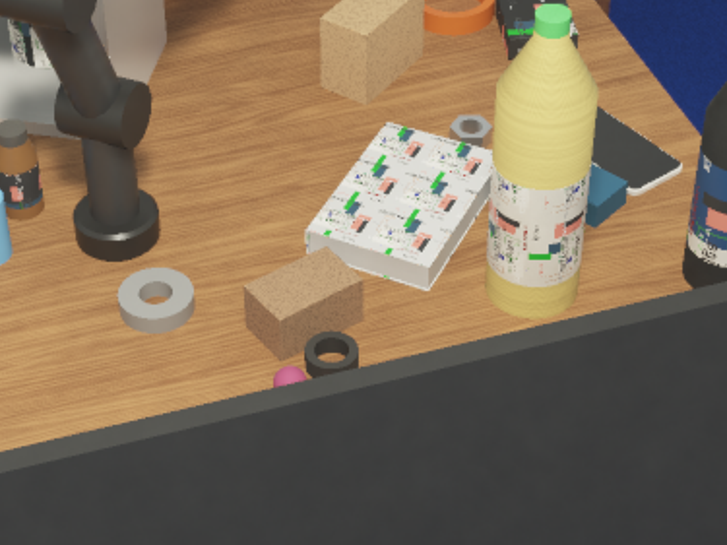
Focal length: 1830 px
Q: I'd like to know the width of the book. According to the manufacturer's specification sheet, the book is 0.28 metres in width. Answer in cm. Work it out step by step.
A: Actual size = 28.0 cm (as stated)
Answer: 28.0 cm
